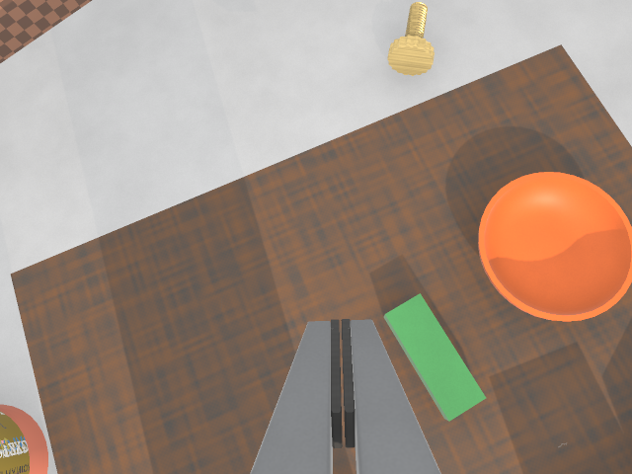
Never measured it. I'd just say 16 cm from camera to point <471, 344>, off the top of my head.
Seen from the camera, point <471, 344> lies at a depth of 25.5 cm.
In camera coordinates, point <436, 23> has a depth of 31.5 cm.
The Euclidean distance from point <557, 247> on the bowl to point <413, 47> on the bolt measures 14.6 cm.
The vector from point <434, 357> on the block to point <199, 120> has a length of 20.8 cm.
